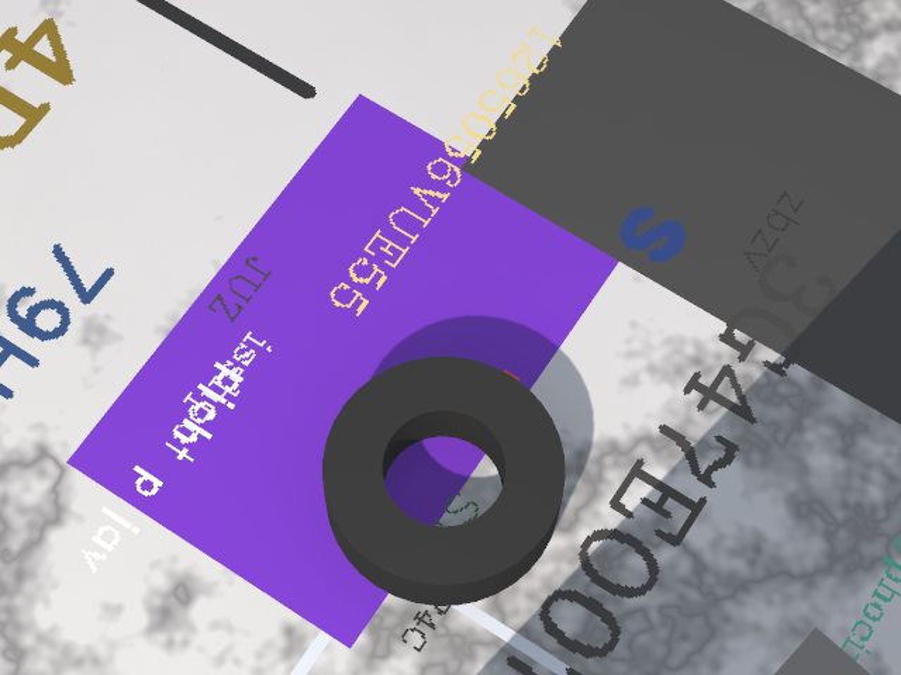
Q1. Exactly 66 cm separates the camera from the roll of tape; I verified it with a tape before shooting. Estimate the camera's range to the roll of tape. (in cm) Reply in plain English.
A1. 66 cm from the camera.

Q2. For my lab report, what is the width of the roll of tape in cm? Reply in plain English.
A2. 8.5 cm

